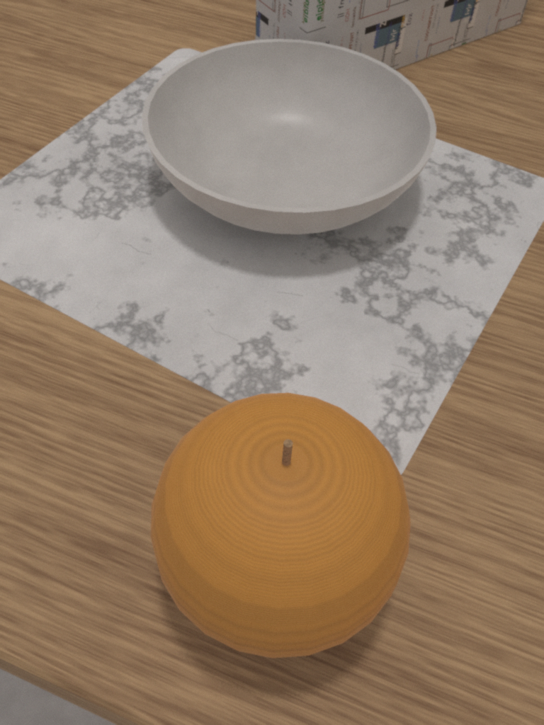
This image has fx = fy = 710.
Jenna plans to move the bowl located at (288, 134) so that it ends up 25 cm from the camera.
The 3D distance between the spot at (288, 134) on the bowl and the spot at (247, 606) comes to 29.6 cm.
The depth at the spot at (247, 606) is 19.2 cm.
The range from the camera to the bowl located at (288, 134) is 41.1 cm.
